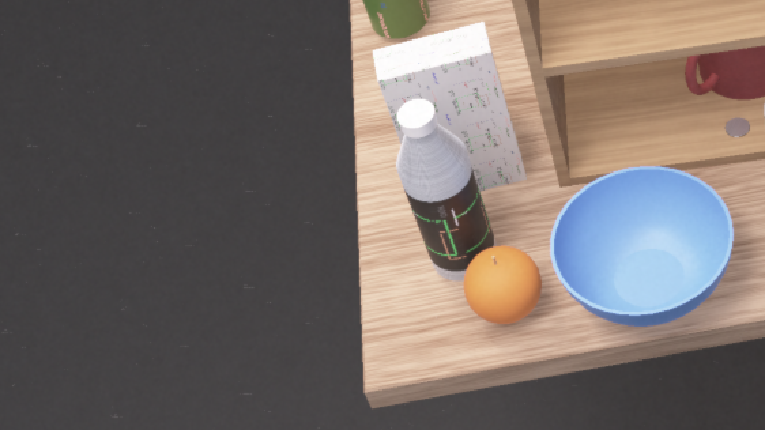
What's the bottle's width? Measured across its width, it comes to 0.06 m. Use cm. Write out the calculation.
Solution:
Physical size ≈ 6.0 cm (given)
So the width is 6.0 cm.
